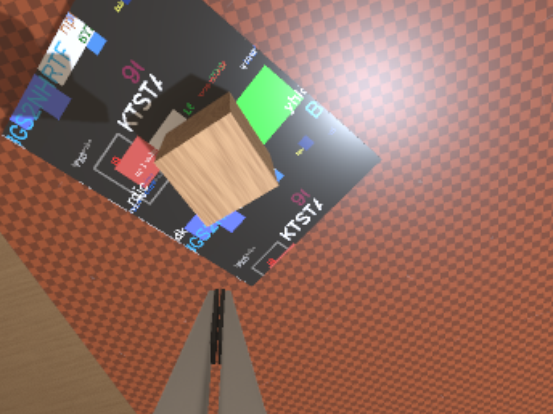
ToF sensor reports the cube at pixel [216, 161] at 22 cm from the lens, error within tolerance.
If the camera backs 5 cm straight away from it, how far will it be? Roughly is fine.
27 cm
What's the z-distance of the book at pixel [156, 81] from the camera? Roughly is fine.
24 cm
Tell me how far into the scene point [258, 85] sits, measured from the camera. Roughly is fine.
25 cm
